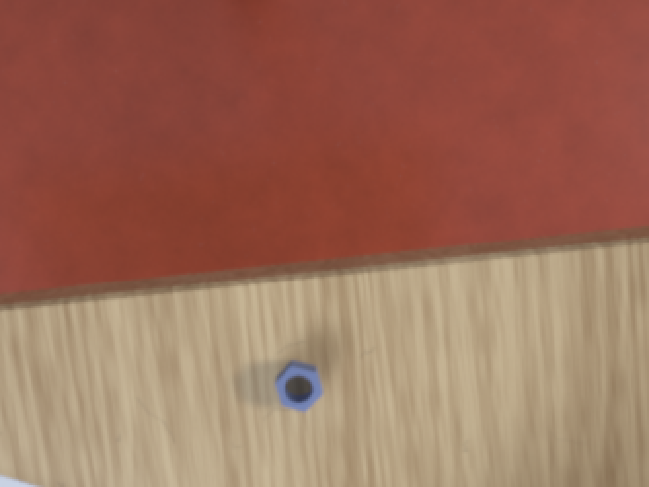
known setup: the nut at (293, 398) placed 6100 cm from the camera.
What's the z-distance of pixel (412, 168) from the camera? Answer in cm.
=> roughly 121.8 cm
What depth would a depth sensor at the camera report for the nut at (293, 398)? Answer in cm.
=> Roughly 31.6 cm. The 6100 cm figure must have the wrong number or unit.
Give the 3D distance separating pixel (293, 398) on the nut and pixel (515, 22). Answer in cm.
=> roughly 99.1 cm
